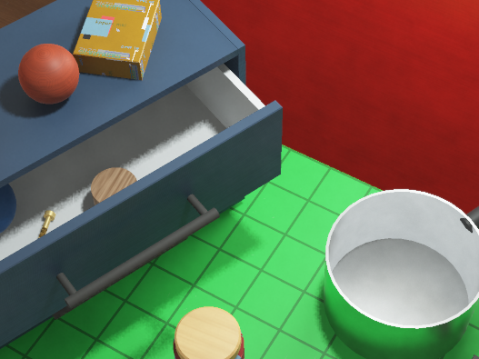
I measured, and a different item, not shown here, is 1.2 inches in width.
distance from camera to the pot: 46 inches
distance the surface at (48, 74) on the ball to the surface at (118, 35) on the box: 4 inches
